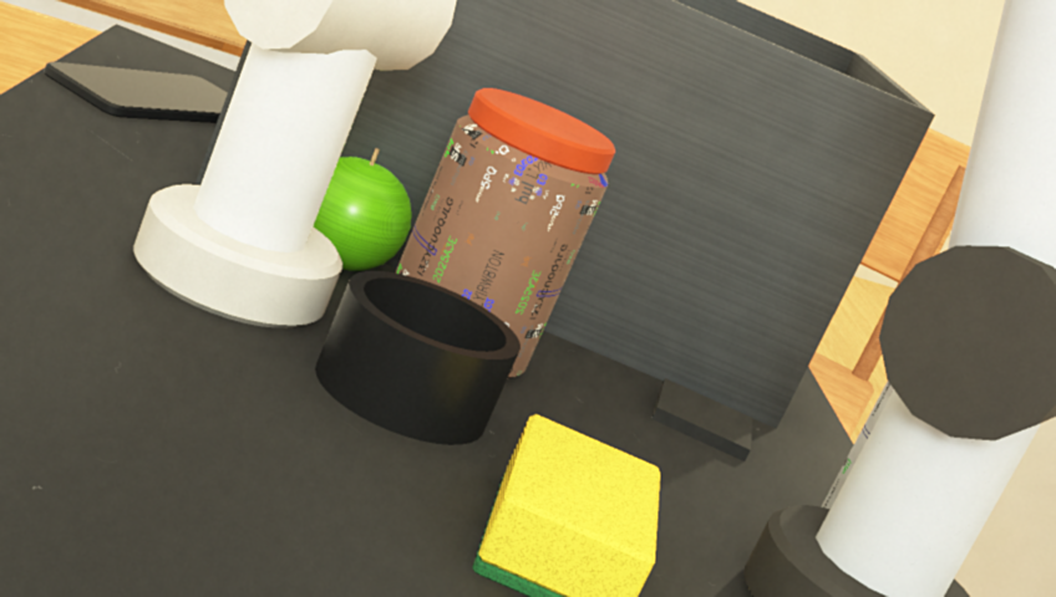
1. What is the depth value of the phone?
It's about 41 inches away.
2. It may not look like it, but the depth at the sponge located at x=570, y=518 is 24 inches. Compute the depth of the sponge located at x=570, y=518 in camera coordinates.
24 inches.
